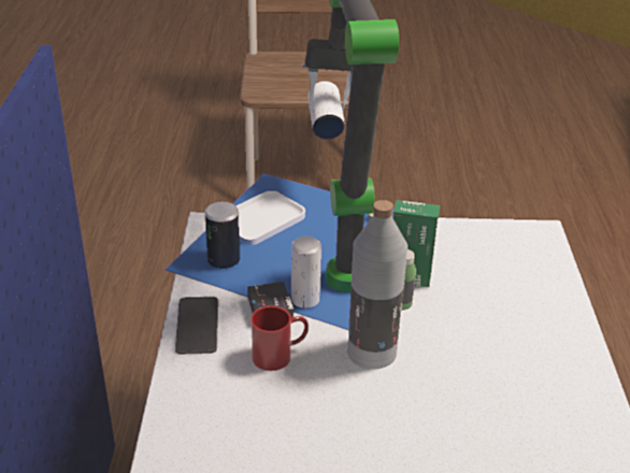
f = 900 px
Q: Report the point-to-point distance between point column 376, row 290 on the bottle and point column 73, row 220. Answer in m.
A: Roughly 0.79 m
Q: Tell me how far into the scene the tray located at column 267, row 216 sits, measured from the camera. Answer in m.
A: Roughly 1.92 m
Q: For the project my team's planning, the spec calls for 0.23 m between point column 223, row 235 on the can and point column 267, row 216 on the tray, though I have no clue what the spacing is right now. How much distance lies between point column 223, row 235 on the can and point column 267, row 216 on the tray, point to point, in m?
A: Roughly 0.22 m
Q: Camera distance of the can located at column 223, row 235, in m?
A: Roughly 1.72 m
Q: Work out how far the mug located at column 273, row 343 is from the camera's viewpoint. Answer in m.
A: Roughly 1.51 m
